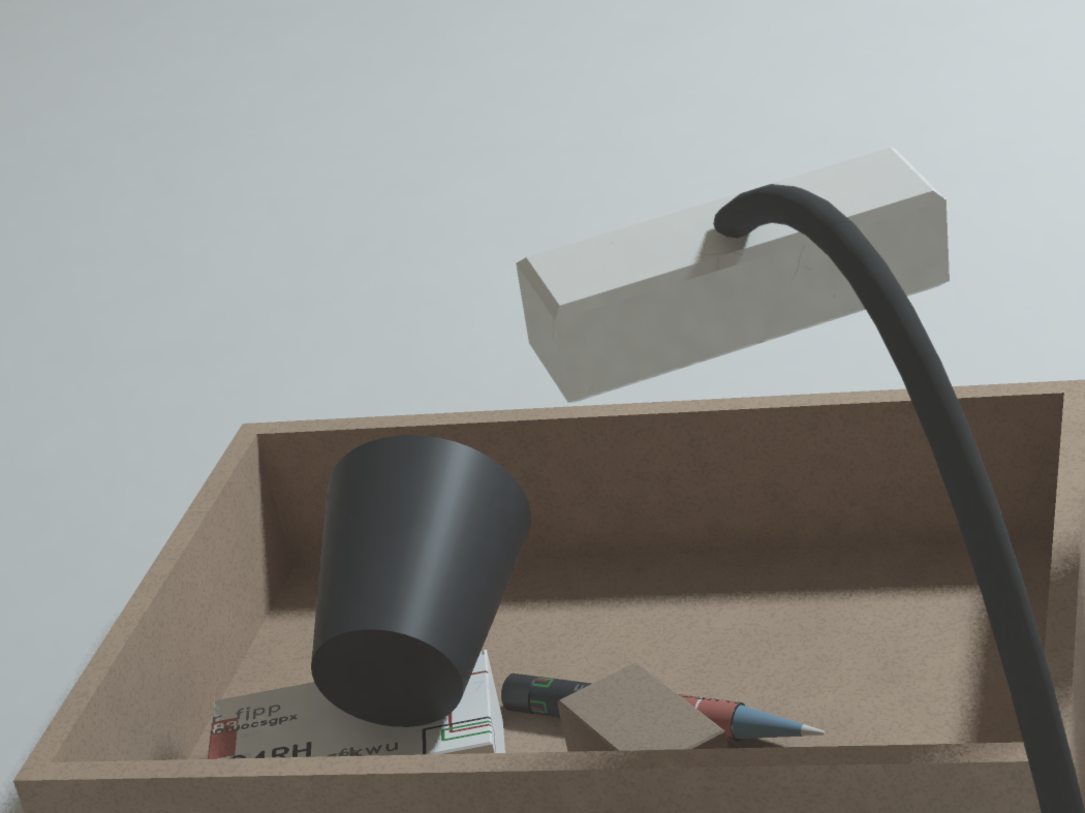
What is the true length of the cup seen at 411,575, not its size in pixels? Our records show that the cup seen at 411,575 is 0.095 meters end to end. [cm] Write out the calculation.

Actual size = 9.5 cm (as stated)
No estimate is needed, so the answer is 9.5 cm.
